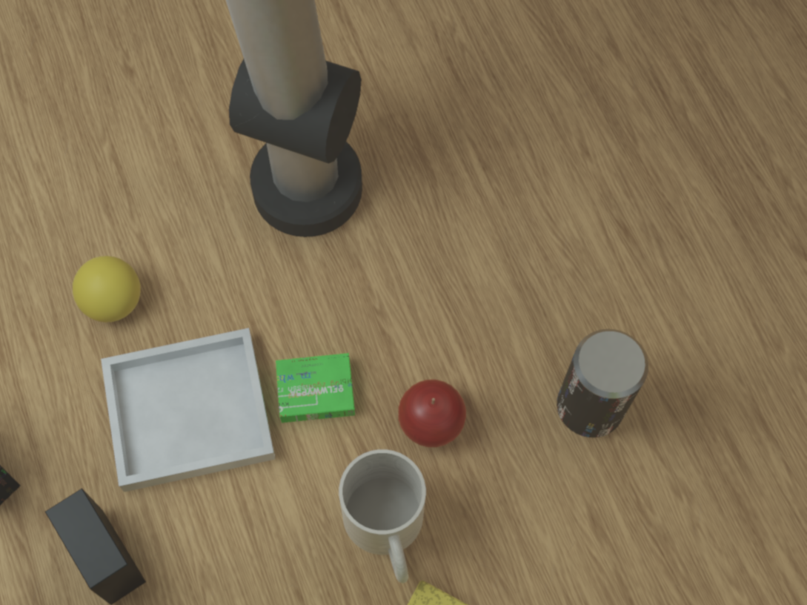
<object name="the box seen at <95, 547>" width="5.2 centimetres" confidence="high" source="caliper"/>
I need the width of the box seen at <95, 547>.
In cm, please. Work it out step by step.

Real size ≈ 5.2 cm (given)
No estimate is needed, so the answer is 5.2 cm.
